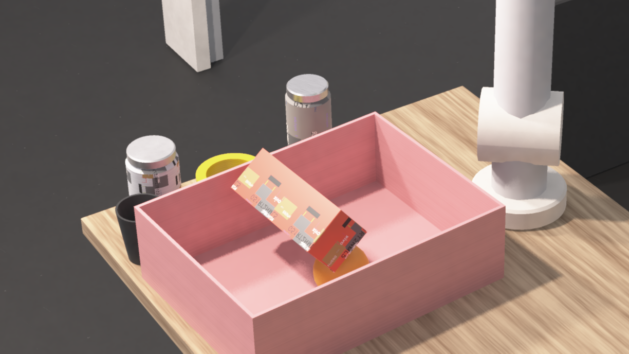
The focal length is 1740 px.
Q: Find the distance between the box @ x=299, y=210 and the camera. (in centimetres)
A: ~230 centimeters
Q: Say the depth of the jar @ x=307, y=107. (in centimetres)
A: ~256 centimeters
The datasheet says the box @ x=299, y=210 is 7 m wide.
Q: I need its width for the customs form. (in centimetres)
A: I think there's been a mix-up: it looks like 7 centimeters, not 7 m.
